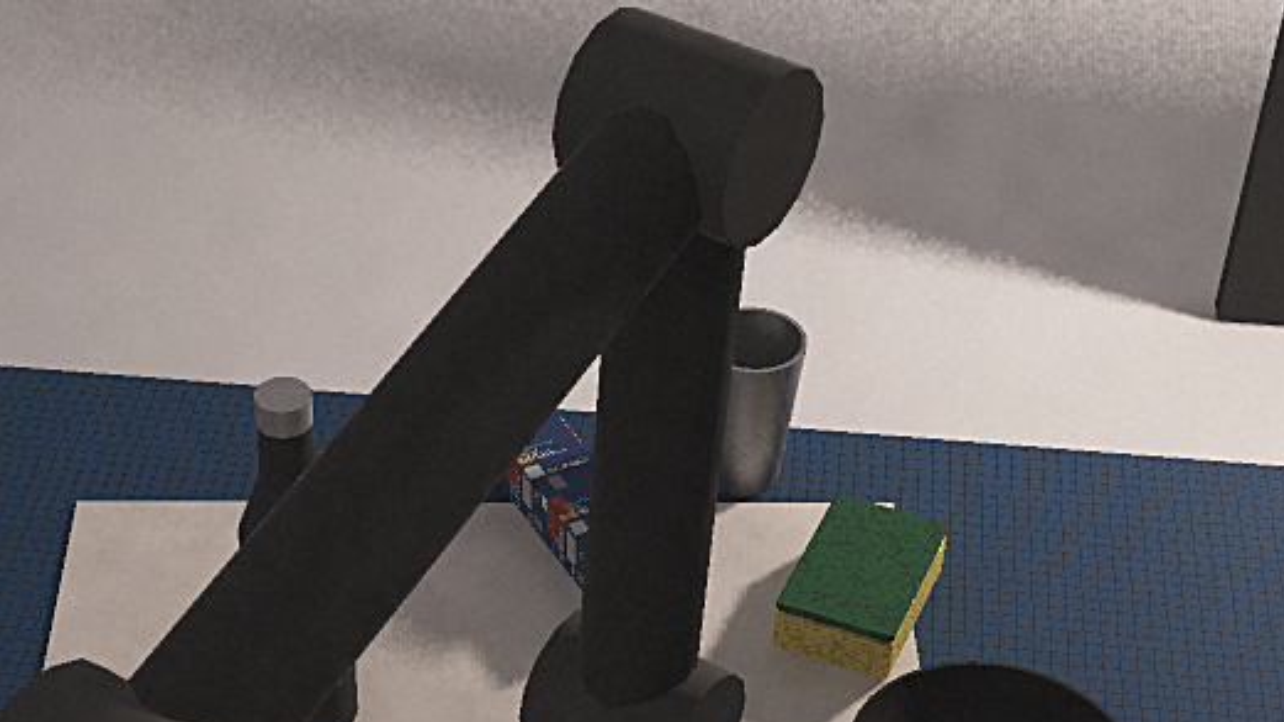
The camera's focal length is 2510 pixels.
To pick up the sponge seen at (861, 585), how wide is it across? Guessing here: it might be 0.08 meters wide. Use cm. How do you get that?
Distance from the camera ≈ 147.0 cm
Endpoints: (801, 556), (919, 613)
Span in the image = √((919 - 801)² + (613 - 556)²) = 131 px
True span = distance from the camera × span in the image / focal length = 147.0 × 131 / 2510 = 7.7 cm
